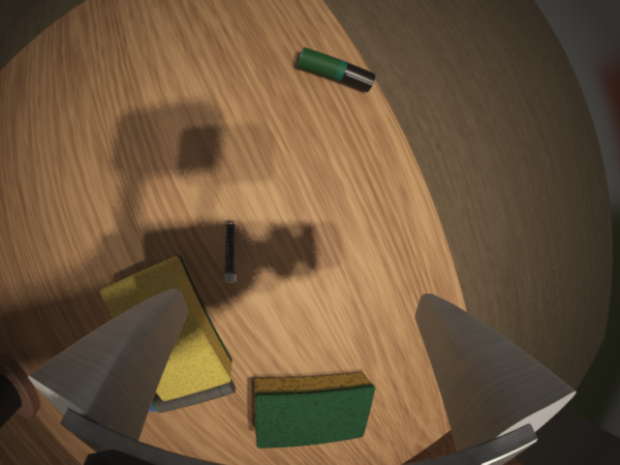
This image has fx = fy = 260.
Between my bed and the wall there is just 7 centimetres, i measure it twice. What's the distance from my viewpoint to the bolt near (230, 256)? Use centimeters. 20 centimetres
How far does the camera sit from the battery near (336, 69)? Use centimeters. 20 centimetres
